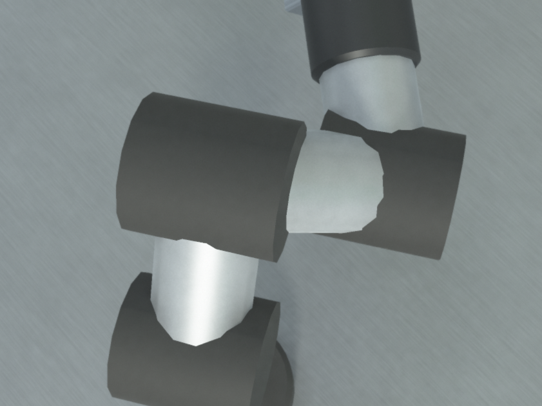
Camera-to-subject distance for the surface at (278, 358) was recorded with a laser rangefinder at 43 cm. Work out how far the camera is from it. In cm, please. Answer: 43 cm.
